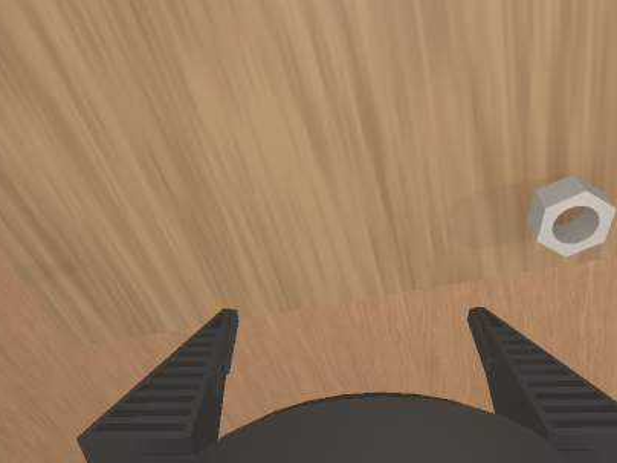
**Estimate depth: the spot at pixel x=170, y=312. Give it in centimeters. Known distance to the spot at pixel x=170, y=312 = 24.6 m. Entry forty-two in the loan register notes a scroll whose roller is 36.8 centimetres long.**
24.6 m can't be right. It looks like about 24.6 centimetres.

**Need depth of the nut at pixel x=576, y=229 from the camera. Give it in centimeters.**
roughly 20 centimetres

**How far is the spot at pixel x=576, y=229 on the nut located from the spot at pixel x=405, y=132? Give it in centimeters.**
roughly 8 centimetres

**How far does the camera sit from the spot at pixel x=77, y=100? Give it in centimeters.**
roughly 19 centimetres

